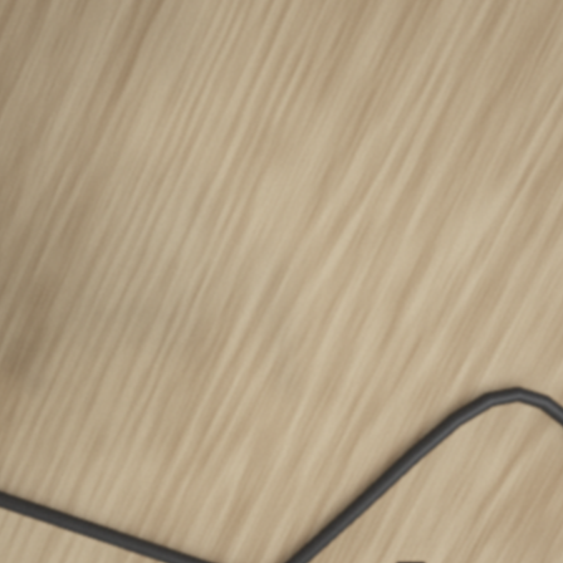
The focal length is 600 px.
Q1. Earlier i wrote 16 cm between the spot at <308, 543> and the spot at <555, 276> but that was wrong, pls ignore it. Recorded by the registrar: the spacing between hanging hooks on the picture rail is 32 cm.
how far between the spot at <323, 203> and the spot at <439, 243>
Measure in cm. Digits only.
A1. 4.8

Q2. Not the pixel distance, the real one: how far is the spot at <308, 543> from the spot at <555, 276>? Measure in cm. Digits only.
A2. 14.5

